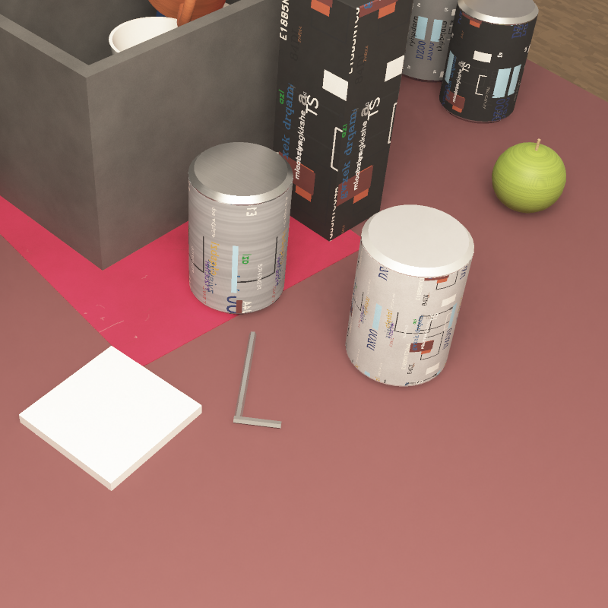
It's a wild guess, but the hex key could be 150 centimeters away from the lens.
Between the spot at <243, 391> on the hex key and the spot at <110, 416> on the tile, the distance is 9.3 centimeters.
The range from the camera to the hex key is 67.6 centimeters.
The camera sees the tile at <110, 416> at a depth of 65.1 centimeters.
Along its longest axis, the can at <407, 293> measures 12.5 centimeters.
